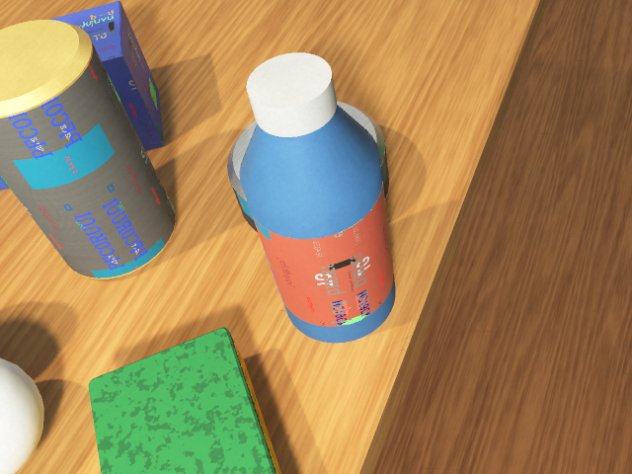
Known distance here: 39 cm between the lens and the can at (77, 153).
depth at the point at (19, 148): 37.5 cm
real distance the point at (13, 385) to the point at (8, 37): 20.3 cm
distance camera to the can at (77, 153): 39 cm
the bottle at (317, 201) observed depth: 32 cm
